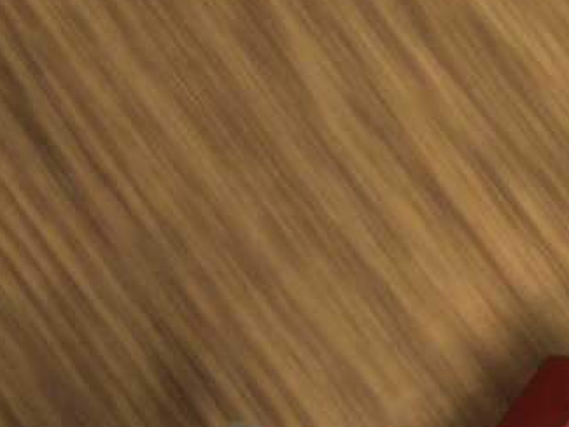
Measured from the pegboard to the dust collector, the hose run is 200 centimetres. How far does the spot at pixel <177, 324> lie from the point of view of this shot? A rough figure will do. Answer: 22 centimetres
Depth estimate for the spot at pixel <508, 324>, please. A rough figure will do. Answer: 22 centimetres
